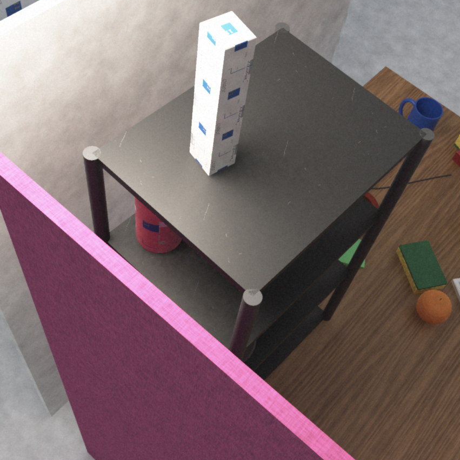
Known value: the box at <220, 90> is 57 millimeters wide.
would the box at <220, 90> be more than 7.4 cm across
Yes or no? no
